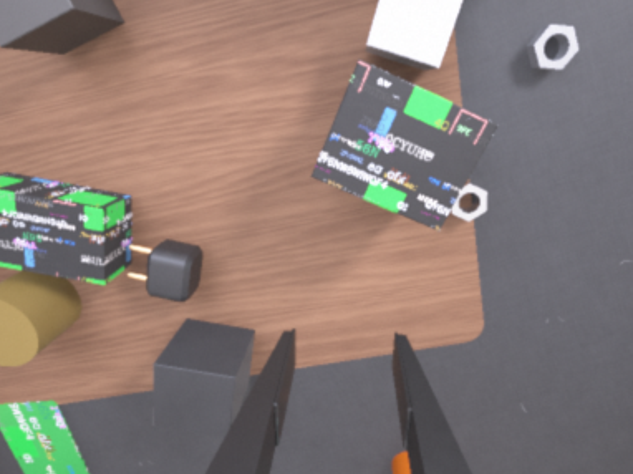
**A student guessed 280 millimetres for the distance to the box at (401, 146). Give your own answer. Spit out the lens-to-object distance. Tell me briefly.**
156 millimetres.

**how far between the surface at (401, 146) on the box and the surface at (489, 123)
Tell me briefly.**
Roughly 36 millimetres in a straight line.

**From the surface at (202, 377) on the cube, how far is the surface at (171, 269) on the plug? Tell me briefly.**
Roughly 64 millimetres.

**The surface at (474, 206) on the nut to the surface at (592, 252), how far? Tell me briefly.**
Around 84 millimetres, point to point.

